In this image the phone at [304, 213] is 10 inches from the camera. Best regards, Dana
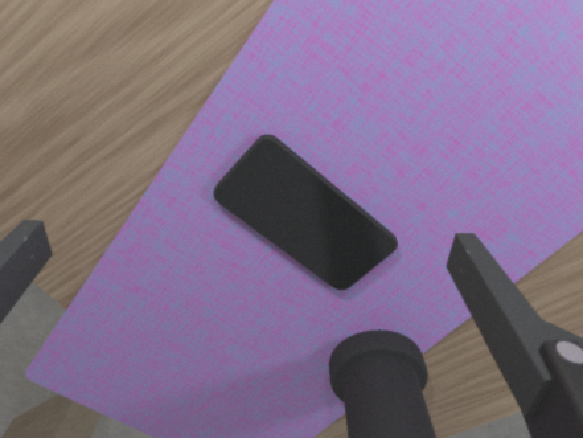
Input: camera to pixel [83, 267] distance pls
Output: 11.3 inches
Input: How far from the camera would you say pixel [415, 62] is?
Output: 8.5 inches
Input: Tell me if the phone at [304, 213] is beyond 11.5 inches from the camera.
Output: no
